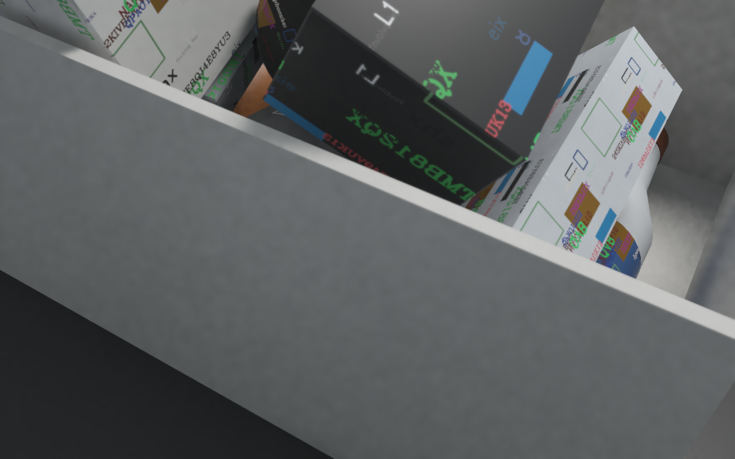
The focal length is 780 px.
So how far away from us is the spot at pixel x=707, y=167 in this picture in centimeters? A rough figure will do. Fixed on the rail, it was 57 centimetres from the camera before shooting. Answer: 57 centimetres
